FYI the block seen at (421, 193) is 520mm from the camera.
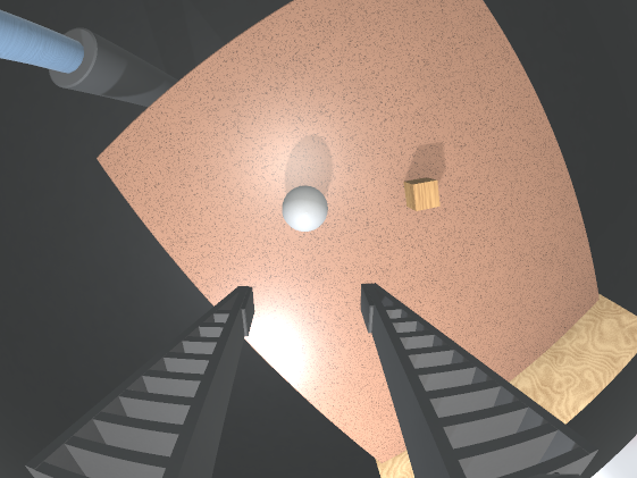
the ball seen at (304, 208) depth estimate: 481mm
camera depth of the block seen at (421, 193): 520mm
